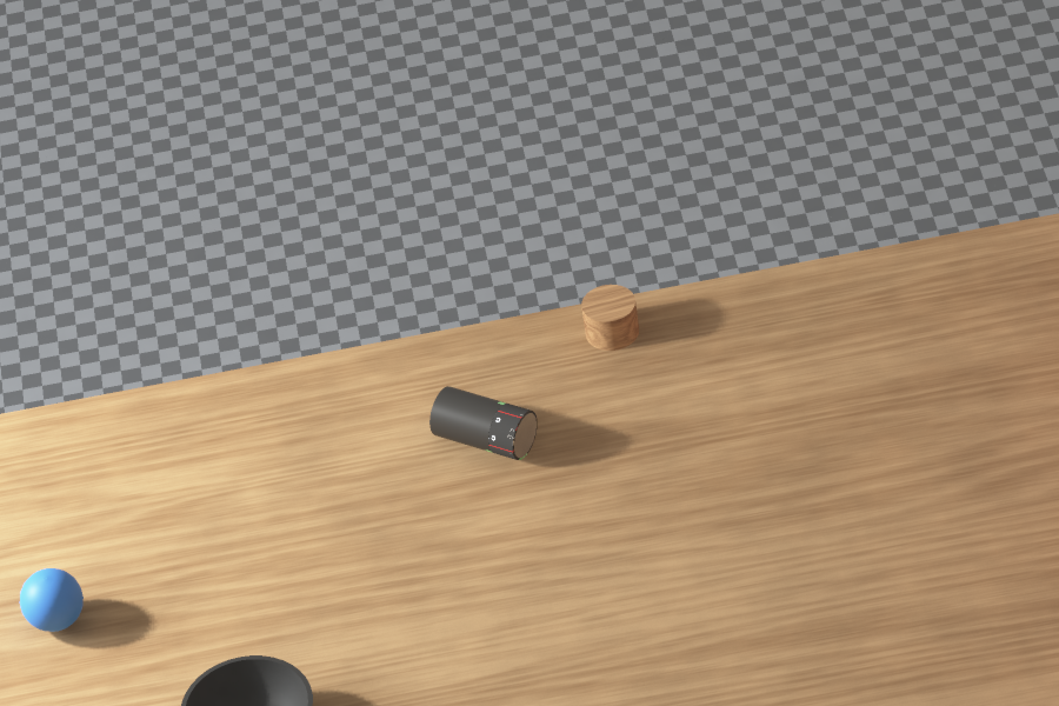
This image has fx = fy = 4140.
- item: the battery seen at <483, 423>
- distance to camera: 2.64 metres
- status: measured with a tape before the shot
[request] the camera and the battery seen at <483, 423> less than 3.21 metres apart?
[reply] yes
